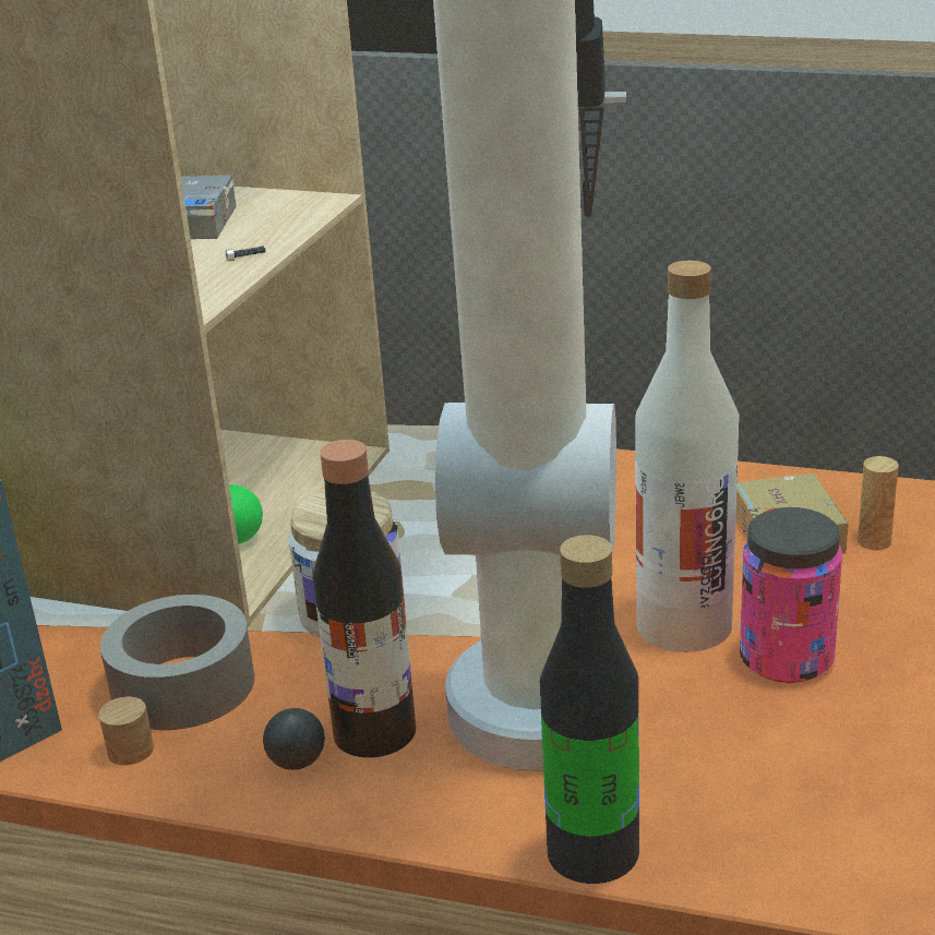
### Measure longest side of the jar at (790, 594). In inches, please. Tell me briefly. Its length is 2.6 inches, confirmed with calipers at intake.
Based on your figure, 2.6 inches.

